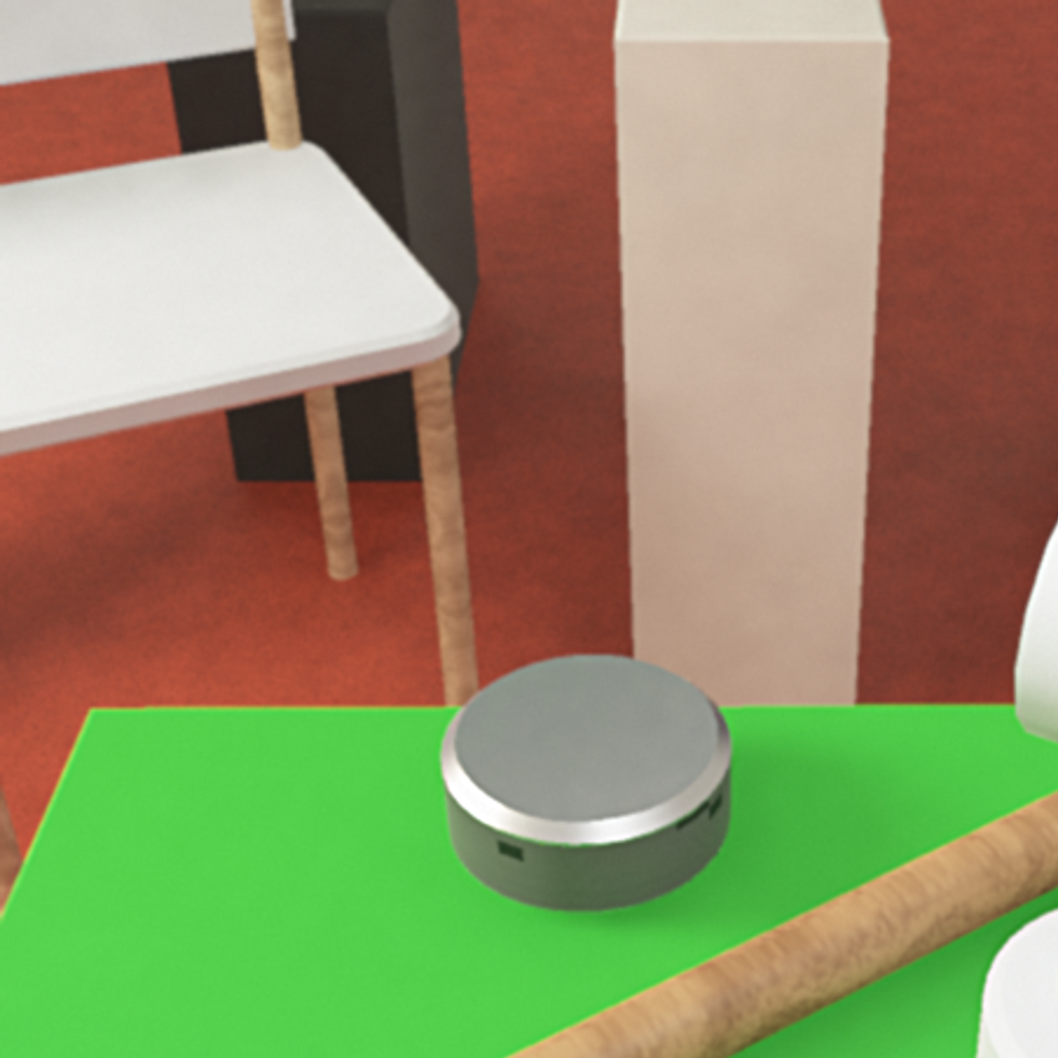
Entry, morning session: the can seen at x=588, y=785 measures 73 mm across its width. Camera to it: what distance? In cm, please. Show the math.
Actual size ≈ 7.3 cm, as given
Edges: (445, 785), (731, 785)
Size in pixels = 731 − 445 = 286 px
Focal length ≈ 1880 px
Depth = focal length × actual size ÷ size in pixels = 1880 × 7.3 ÷ 286 = 48.0 cm
